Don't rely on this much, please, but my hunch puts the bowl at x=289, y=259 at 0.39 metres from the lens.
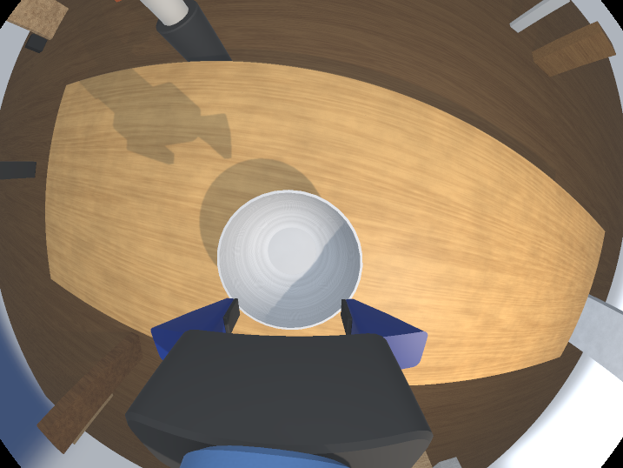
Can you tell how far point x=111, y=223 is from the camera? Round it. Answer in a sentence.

Point x=111, y=223 sits 0.32 metres from the camera.

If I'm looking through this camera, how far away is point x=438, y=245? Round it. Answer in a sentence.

The depth of point x=438, y=245 is 0.34 metres.

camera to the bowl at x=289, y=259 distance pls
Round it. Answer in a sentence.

Relative to the camera, the bowl at x=289, y=259 sits at a depth of 0.33 metres.

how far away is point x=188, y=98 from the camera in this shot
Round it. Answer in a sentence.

The depth of point x=188, y=98 is 0.29 metres.

